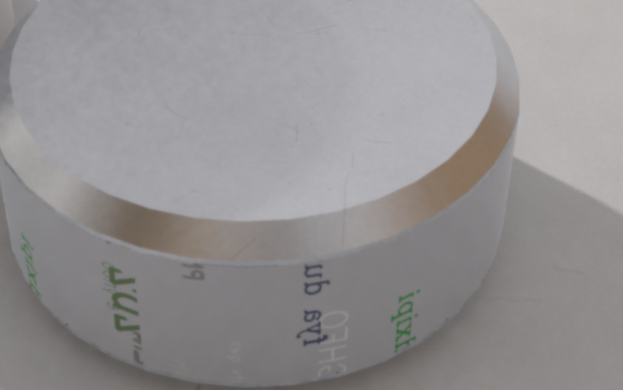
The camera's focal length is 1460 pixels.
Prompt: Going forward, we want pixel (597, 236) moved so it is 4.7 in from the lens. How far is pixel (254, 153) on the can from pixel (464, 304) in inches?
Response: Around 1.8 in.

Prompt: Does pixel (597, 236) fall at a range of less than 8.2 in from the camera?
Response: No

